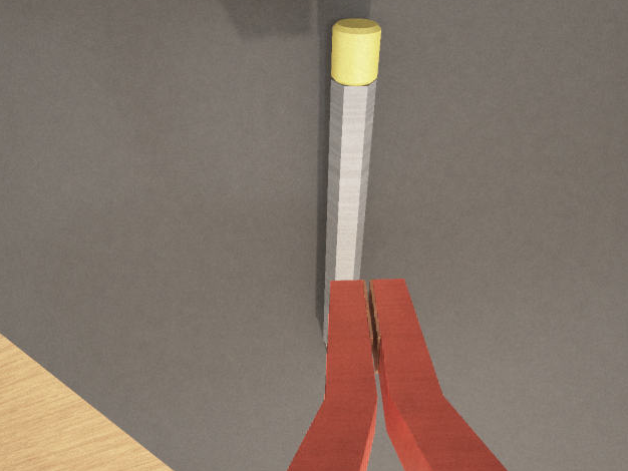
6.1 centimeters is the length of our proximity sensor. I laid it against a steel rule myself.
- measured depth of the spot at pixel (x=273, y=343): 18 centimeters.
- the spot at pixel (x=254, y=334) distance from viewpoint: 17.6 centimeters.
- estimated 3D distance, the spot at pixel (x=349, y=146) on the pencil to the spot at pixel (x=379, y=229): 3.7 centimeters.
